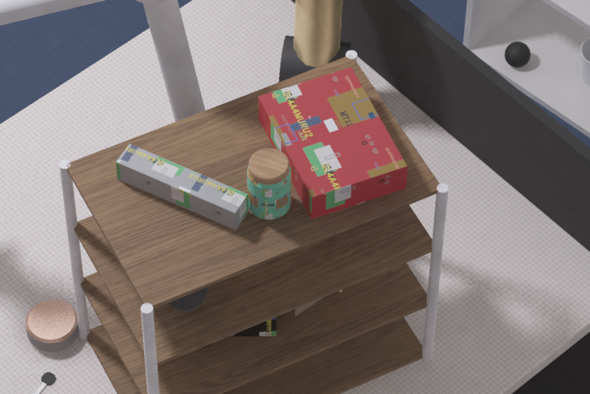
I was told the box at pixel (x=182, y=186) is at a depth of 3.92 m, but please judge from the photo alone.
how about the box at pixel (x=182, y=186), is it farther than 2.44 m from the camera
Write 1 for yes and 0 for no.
1

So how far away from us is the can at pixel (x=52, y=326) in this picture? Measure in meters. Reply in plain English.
The depth of the can at pixel (x=52, y=326) is 3.84 m.

